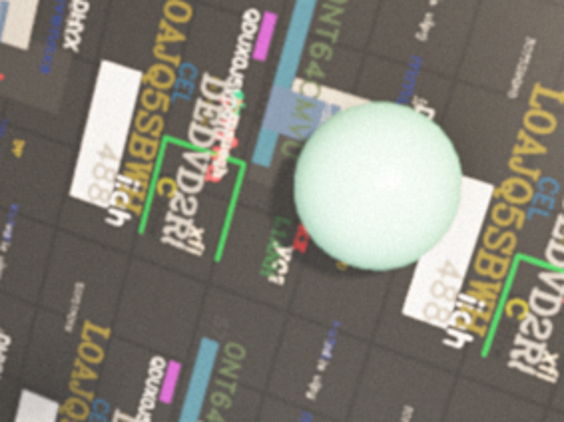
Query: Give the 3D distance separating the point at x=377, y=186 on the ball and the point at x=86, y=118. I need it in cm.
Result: 17.3
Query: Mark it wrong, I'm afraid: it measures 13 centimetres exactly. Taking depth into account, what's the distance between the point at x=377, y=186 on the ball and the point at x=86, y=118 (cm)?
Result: 13
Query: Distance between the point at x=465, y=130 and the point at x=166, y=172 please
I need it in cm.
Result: 10.7
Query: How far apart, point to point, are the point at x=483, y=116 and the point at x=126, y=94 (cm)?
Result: 12.7
